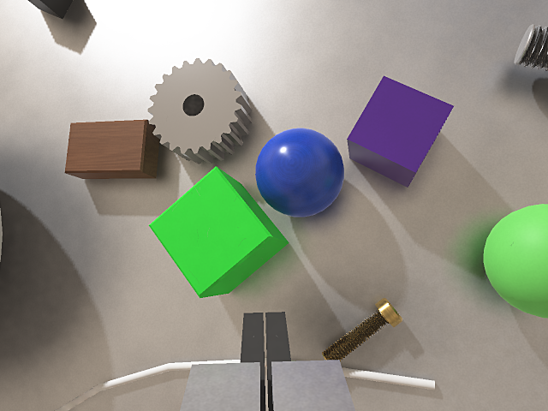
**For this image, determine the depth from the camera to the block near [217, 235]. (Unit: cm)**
Roughly 16.8 centimetres

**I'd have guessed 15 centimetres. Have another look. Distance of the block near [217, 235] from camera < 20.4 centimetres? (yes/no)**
Yes

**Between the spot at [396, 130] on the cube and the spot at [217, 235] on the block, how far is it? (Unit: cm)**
Roughly 8.5 centimetres

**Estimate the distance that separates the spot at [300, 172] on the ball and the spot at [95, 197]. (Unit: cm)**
Roughly 12.8 centimetres

